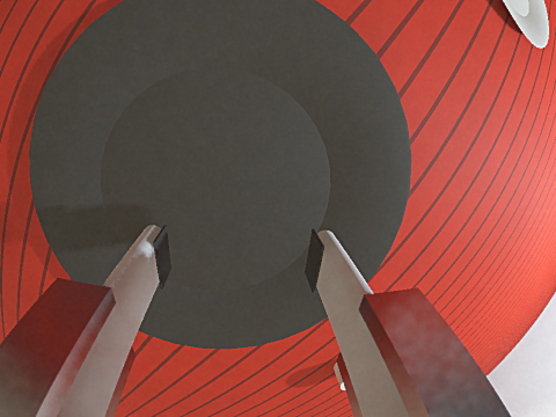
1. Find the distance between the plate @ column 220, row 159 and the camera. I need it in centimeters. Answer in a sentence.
The camera sees the plate @ column 220, row 159 at a depth of 13.5 centimeters.
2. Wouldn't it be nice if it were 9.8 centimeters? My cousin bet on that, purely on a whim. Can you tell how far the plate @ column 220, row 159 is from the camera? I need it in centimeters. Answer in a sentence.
The plate @ column 220, row 159 has a depth from the camera of 13.5 centimeters.
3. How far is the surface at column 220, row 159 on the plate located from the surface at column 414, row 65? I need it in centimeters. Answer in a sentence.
Taking depth into account, the surface at column 220, row 159 on the plate and the surface at column 414, row 65 are 14.6 centimeters apart.
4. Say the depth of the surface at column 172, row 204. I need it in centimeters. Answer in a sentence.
The surface at column 172, row 204 has a depth from the camera of 13.9 centimeters.
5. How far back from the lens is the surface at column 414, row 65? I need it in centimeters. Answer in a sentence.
The surface at column 414, row 65 is at a depth of 13.6 centimeters.
